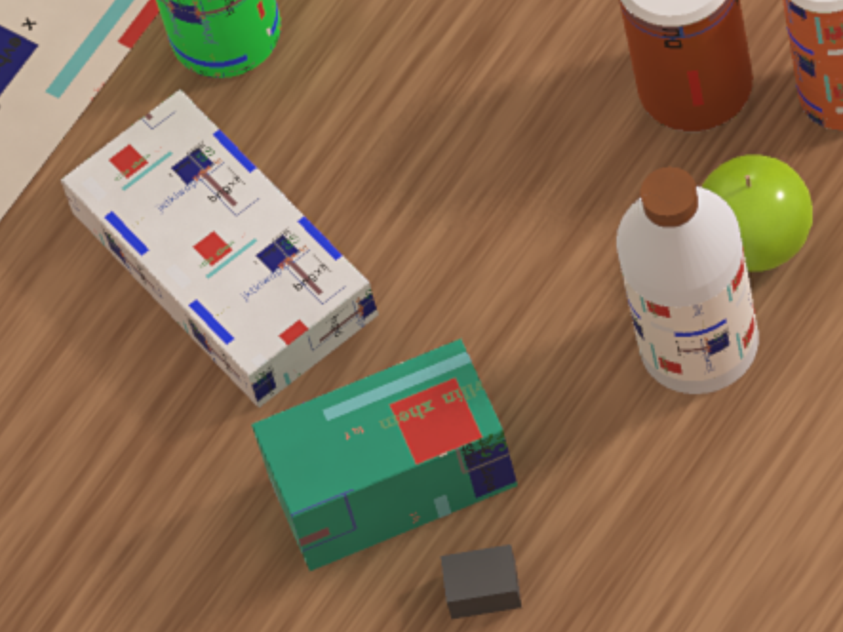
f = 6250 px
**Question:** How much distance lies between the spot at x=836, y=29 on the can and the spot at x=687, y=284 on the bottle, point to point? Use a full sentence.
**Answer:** Measured in 3D, the distance from the spot at x=836, y=29 on the can to the spot at x=687, y=284 on the bottle is 0.18 metres.

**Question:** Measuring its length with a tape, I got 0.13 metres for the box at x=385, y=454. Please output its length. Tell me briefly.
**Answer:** Along its longest axis, the box at x=385, y=454 measures 0.13 metres.

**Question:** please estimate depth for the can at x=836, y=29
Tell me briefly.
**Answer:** The depth of the can at x=836, y=29 is 3.52 metres.

